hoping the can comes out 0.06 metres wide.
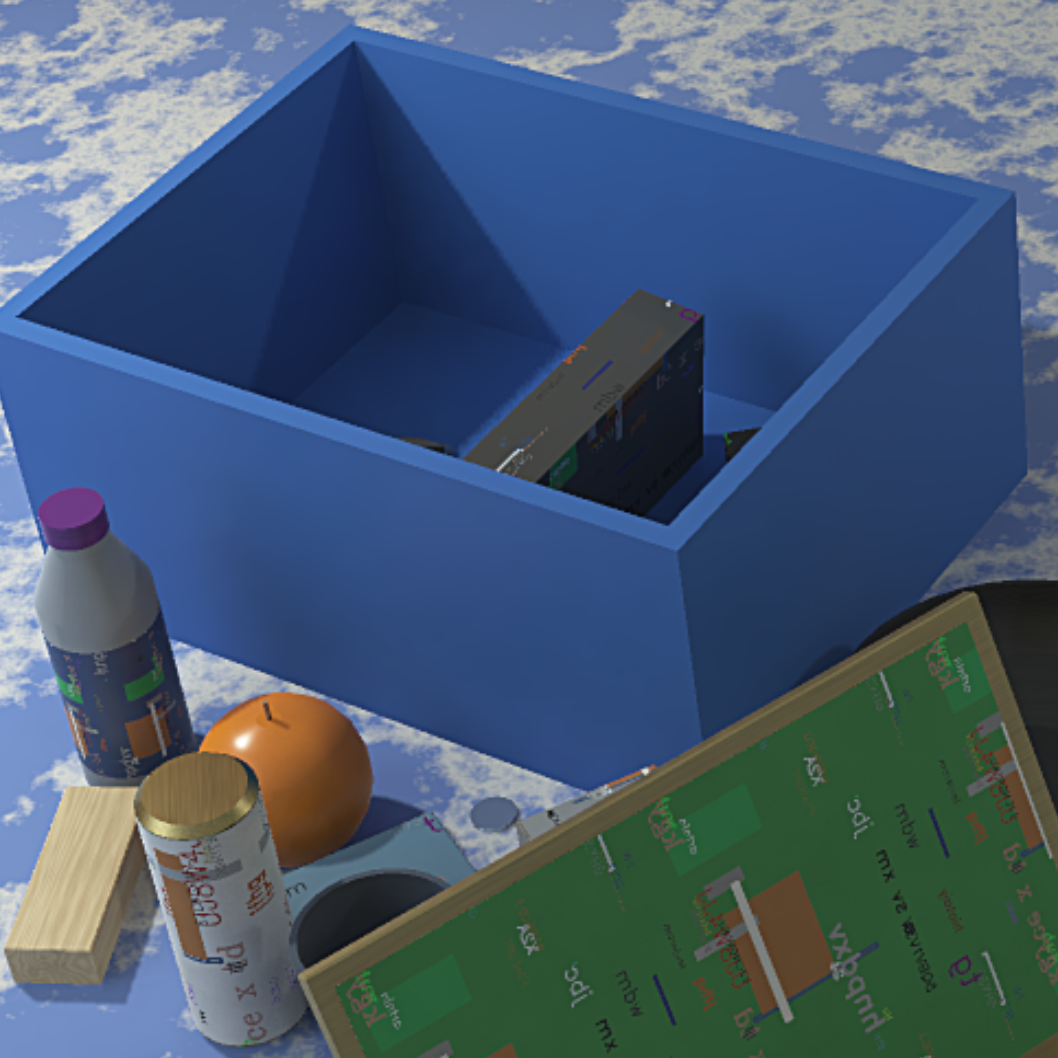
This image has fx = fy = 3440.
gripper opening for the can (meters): 0.05
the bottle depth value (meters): 1.57
